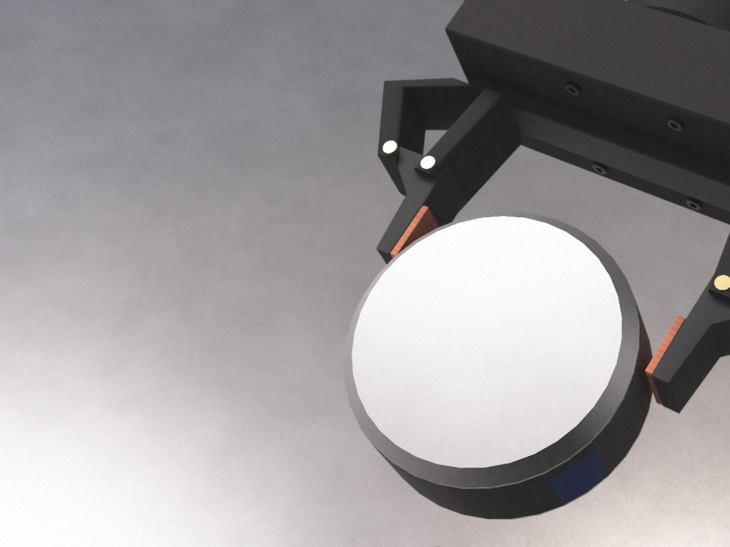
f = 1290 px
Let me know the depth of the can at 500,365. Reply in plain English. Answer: About 34.9 cm.
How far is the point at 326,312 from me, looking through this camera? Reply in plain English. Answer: Somewhere near 79.7 cm.
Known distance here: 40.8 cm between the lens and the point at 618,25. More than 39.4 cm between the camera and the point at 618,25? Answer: yes
